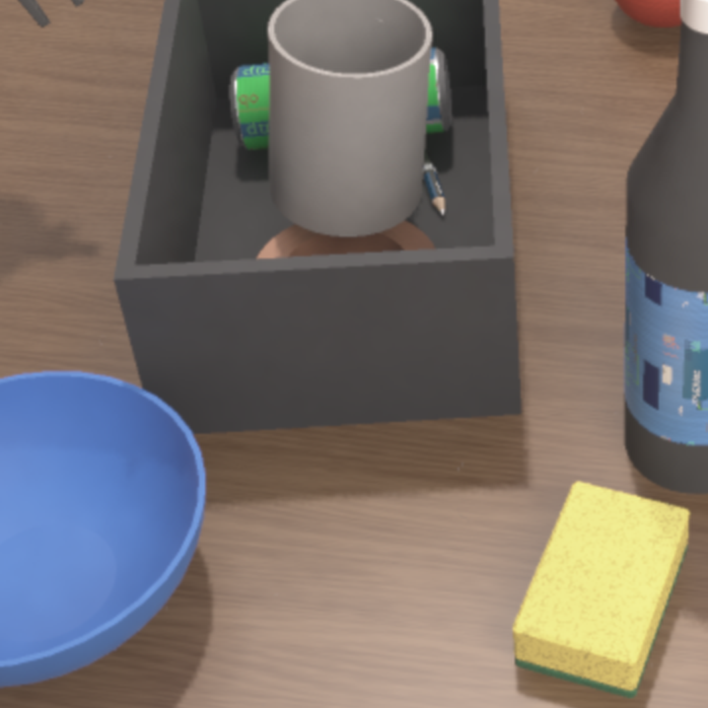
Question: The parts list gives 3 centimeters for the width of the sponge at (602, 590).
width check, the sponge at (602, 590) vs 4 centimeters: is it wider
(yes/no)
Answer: no

